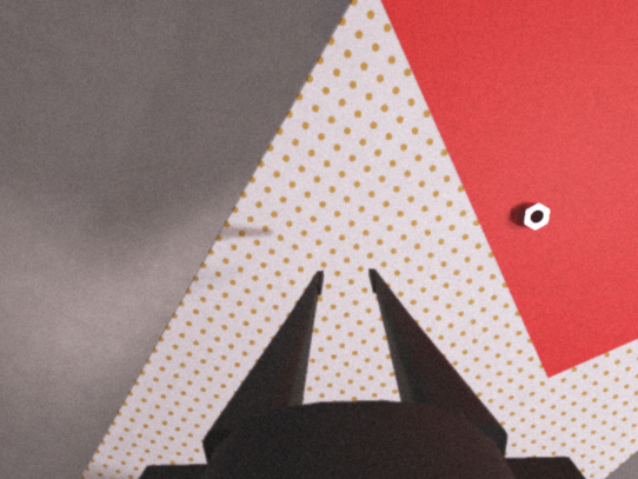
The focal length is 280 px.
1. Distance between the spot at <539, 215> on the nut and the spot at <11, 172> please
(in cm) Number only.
129.6
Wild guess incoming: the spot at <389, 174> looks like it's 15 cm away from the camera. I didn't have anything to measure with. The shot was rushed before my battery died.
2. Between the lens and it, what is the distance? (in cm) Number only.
23.7
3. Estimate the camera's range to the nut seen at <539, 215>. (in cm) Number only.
23.1
